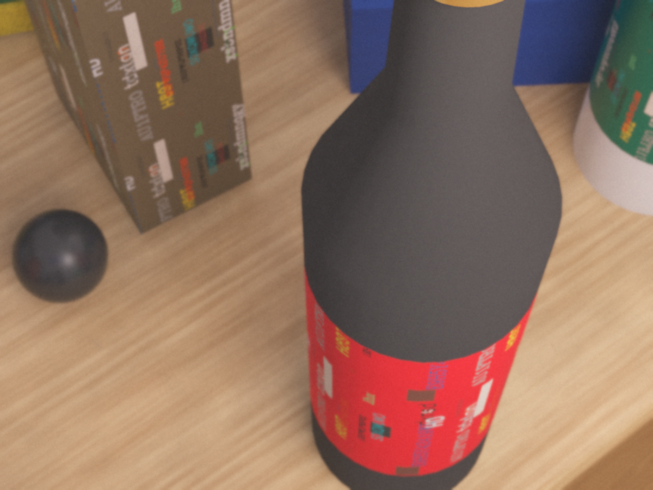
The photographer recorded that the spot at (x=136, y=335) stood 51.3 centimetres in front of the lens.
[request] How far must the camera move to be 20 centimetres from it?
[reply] 31.3 centimetres.
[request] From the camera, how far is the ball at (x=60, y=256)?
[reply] About 48.8 centimetres.
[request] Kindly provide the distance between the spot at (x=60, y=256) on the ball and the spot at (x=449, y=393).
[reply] About 20 centimetres.
